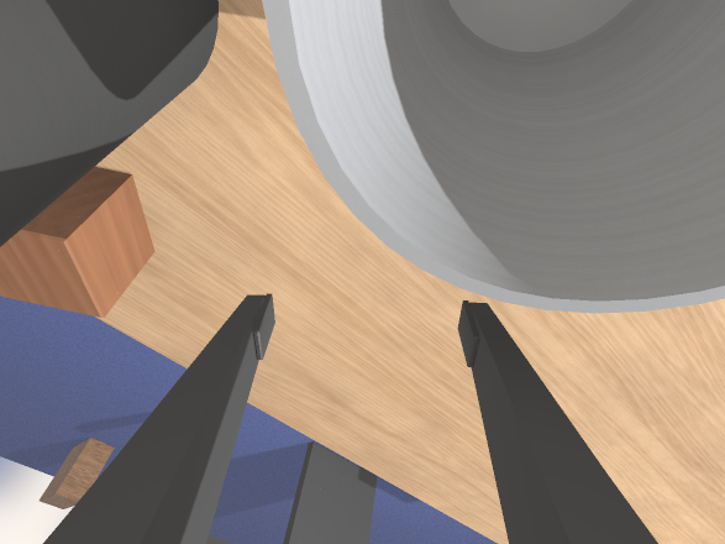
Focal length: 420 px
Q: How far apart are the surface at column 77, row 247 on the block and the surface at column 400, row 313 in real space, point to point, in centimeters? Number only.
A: 13.7
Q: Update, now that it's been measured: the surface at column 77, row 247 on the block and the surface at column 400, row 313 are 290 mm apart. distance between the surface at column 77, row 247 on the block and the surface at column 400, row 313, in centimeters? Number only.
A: 29
